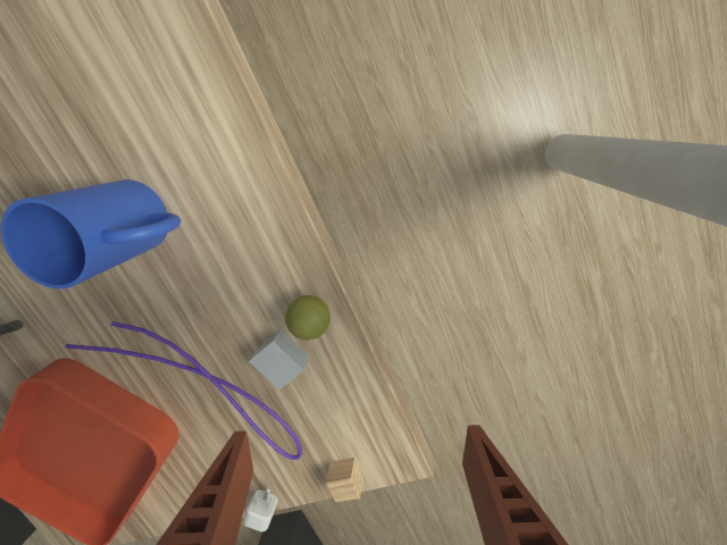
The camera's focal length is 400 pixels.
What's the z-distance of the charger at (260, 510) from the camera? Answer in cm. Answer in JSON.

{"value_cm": 43.8}

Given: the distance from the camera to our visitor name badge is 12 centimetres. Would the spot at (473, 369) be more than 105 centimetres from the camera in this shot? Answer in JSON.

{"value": true}

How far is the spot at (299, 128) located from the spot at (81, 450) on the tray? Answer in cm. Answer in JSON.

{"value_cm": 88}

